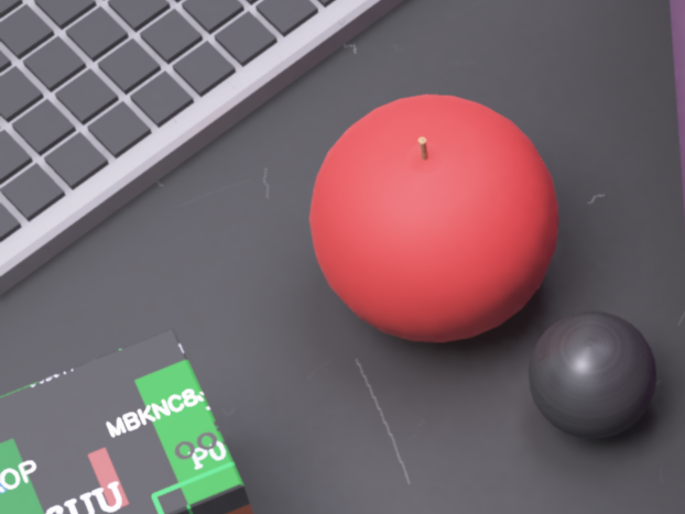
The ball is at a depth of 90cm.
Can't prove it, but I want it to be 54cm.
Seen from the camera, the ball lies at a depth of 90cm.
